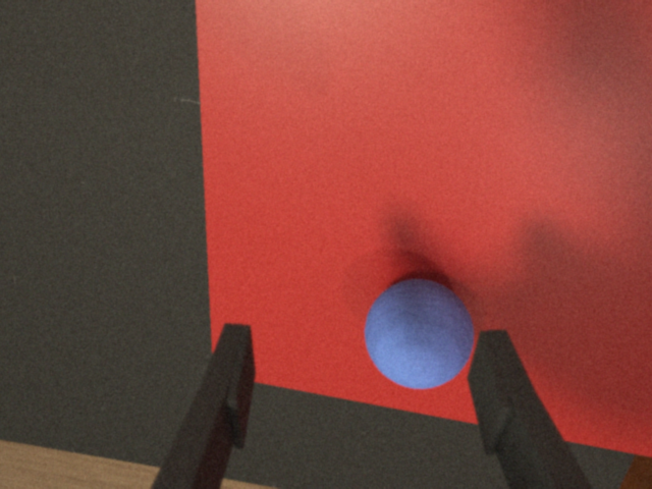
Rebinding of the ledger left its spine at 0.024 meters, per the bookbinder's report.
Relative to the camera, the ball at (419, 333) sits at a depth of 0.271 meters.
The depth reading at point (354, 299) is 0.337 meters.
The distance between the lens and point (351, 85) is 0.27 meters.
